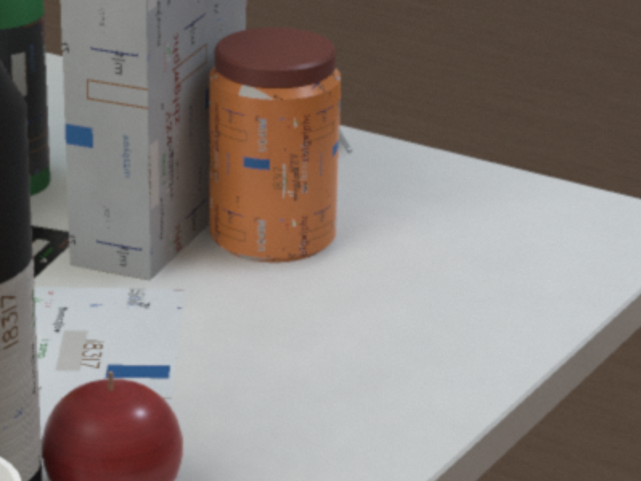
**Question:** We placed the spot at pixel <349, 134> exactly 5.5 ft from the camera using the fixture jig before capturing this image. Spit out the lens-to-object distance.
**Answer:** The camera sees the spot at pixel <349, 134> at a depth of 5.5 ft.

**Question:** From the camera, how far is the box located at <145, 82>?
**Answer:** The camera is separated from the box located at <145, 82> by 4.5 ft.

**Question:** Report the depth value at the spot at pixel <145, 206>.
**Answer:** The spot at pixel <145, 206> is at a depth of 4.6 ft.

